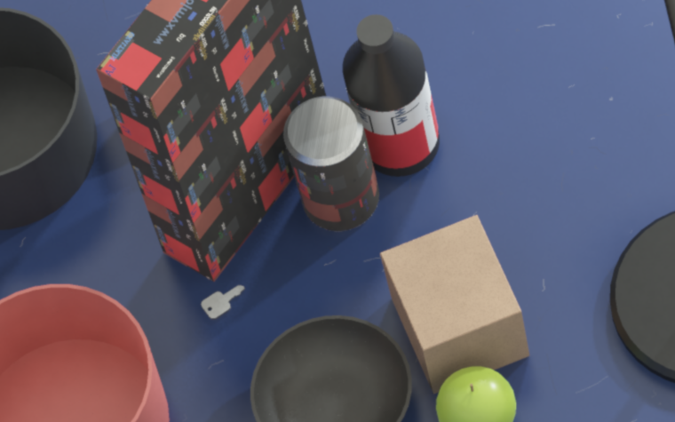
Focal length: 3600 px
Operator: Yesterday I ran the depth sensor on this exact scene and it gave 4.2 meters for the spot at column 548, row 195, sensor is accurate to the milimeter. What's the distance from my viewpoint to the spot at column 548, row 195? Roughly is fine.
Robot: 4.2 meters.
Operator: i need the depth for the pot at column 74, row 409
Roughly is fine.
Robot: 4.1 meters.
